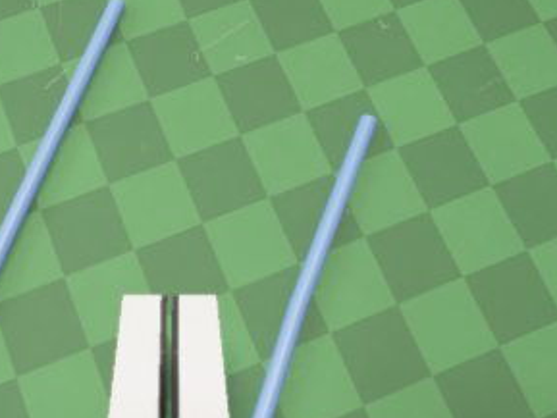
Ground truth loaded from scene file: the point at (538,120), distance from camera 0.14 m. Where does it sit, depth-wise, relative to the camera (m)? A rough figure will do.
0.14 m.
